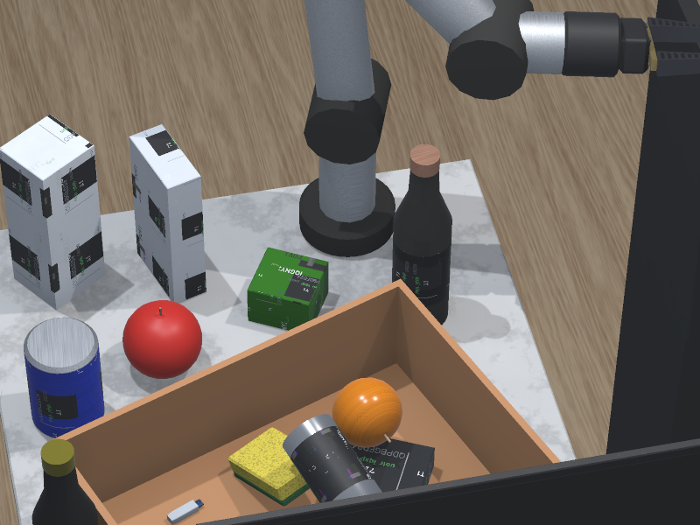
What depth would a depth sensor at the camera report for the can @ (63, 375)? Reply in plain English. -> Roughly 272 cm.
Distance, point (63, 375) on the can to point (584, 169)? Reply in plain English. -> ~175 cm
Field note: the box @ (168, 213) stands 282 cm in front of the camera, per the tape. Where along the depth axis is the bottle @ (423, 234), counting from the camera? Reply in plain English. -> It's 279 cm away.
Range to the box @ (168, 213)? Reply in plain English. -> That's 282 cm.
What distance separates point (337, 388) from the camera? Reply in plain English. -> It's 283 cm away.
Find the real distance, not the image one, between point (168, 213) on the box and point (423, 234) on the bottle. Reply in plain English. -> It comes to 26 cm.
